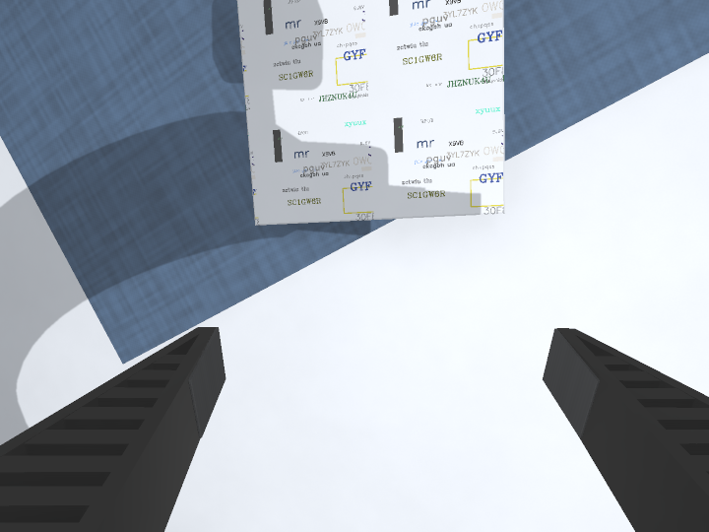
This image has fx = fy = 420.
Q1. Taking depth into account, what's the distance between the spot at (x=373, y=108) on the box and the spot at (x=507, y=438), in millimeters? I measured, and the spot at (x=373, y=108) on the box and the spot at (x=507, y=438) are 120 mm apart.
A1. 120

